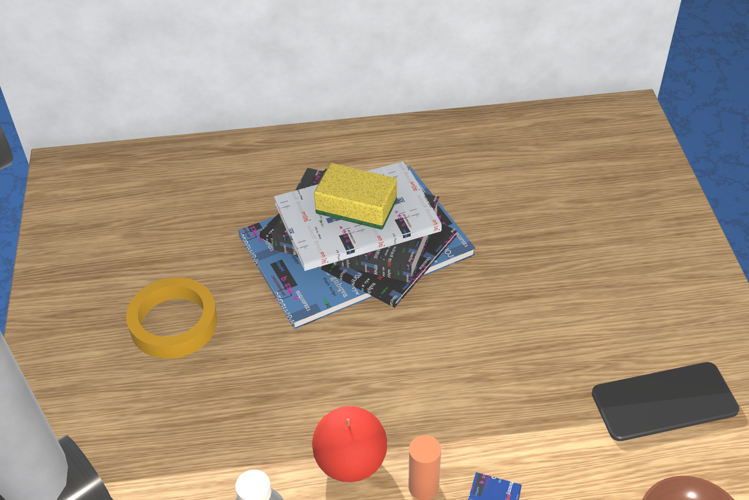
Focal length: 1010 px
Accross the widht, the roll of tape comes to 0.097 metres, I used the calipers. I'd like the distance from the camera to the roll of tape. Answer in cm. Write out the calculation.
Real size ≈ 9.7 cm (as stated)
Edge pixels: (129, 331), (215, 304)
Size in pixels = √((215 - 129)² + (331 - 304)²) = 90 px
Distance = focal length × real size / size in pixels = 1010 × 9.7 / 90 = 108.9 cm
